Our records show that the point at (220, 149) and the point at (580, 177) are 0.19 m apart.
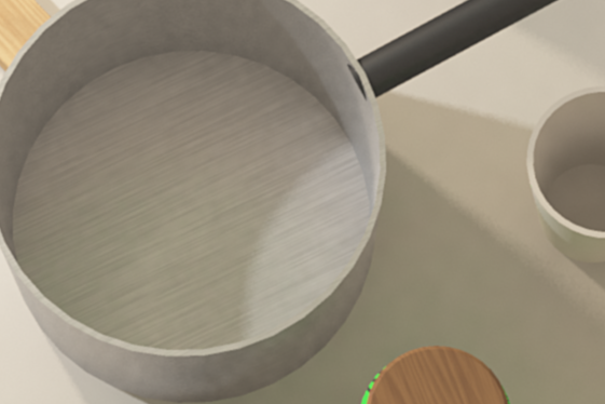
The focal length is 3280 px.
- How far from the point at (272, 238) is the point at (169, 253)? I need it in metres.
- Approx. 0.05 m.
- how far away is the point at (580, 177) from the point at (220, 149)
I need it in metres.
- 0.19 m.
